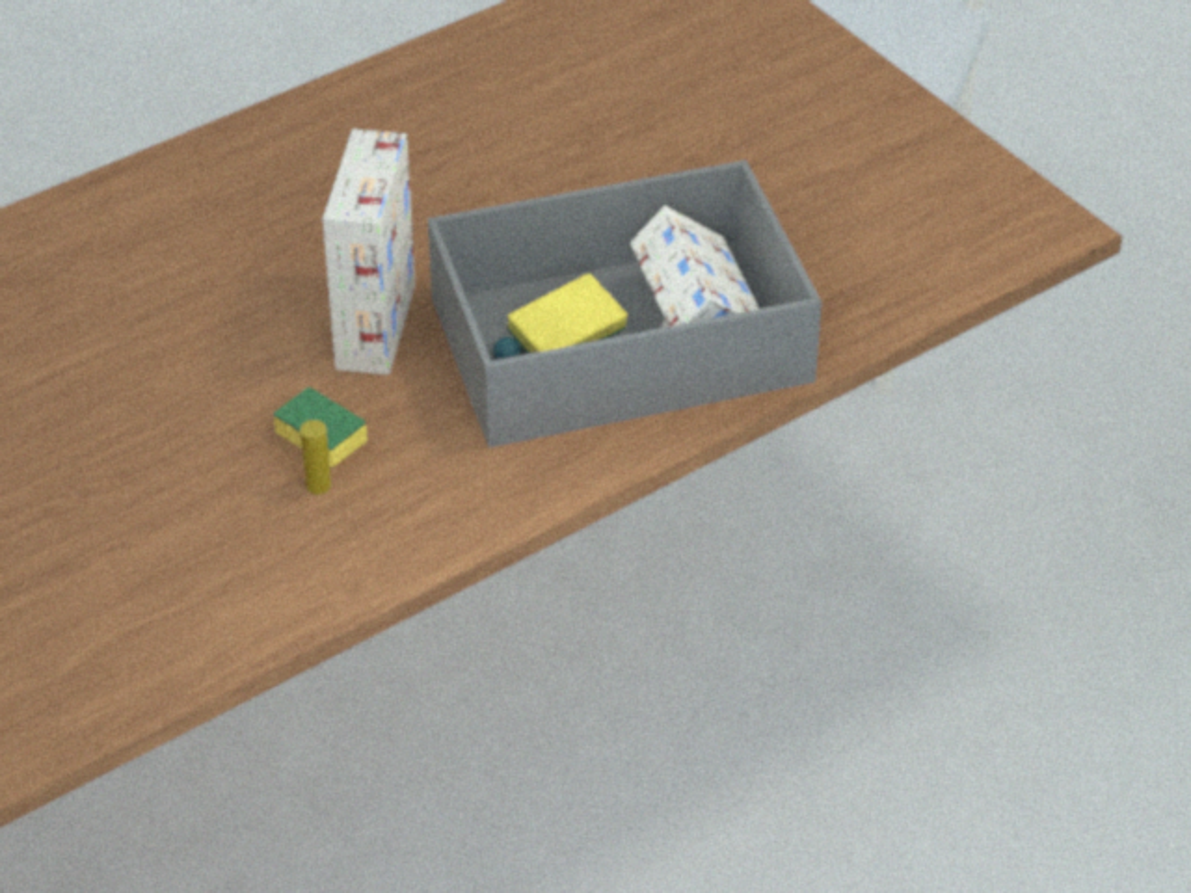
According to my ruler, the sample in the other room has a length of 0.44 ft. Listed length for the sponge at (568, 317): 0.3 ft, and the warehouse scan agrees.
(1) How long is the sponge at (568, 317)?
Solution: 0.3 ft
